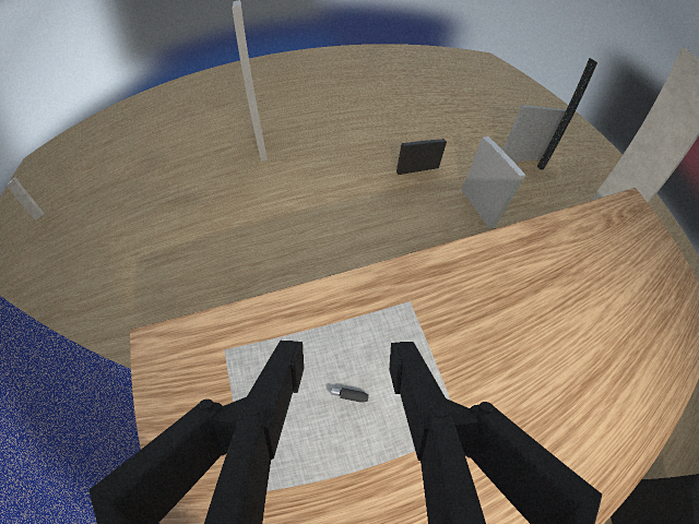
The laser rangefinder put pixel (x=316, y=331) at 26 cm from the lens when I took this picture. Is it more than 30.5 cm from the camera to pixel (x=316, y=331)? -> nope
